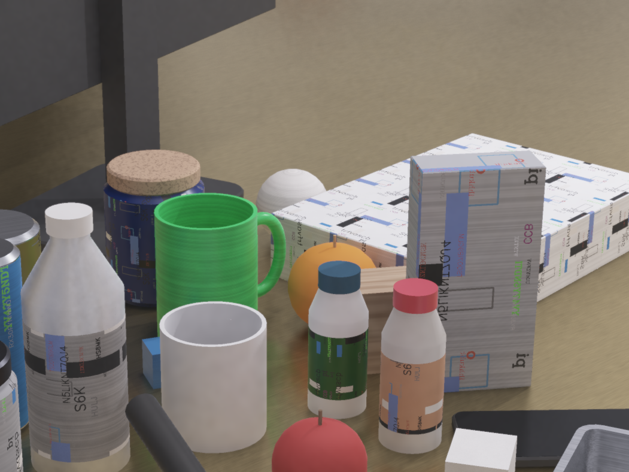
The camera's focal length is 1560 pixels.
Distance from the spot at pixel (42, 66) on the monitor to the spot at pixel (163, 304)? 0.257m.
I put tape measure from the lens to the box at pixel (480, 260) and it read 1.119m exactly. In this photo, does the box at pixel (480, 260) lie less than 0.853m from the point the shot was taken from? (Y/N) N.
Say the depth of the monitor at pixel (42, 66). 1.326m.
